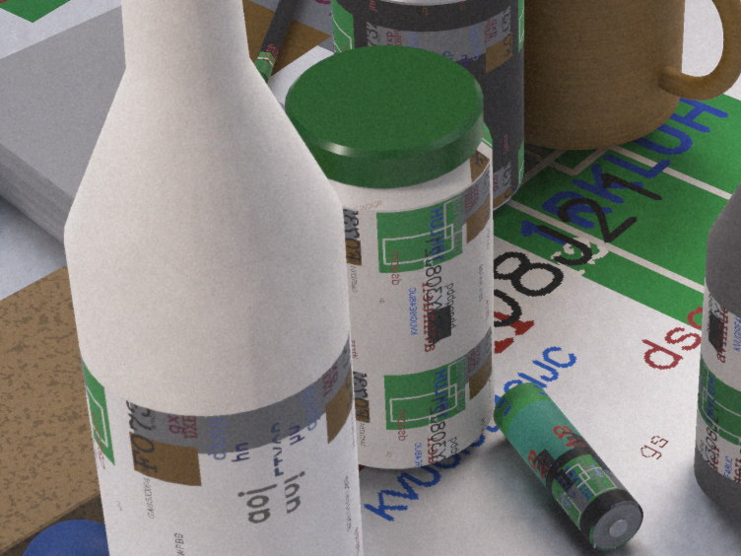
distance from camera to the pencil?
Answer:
~1.091 m
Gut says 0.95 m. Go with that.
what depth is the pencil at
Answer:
~1.091 m
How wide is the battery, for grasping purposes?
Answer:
~0.02 m
